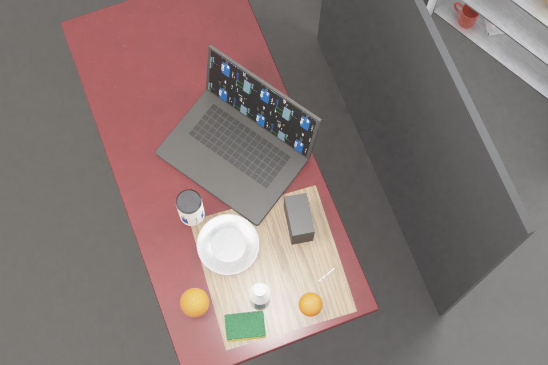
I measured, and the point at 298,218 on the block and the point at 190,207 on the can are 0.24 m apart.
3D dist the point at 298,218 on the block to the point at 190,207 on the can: 0.24 m
